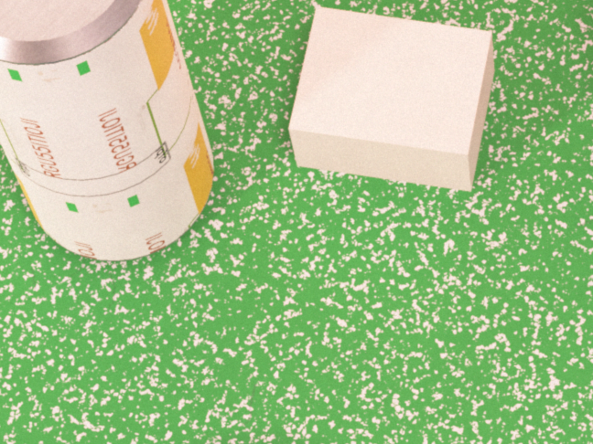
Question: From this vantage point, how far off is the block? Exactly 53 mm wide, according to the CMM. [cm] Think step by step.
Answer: Physical size ~ 5.3 cm (your figure)
Opposite edges: (299, 84), (486, 112)
Size in the image = sqrt((486 - 299)**2 + (112 - 84)**2) = 189 px
Focal length ~ 2720 px
Depth = focal length * physical size / size in the image = 2720 * 5.3 / 189 = 76.3 cm
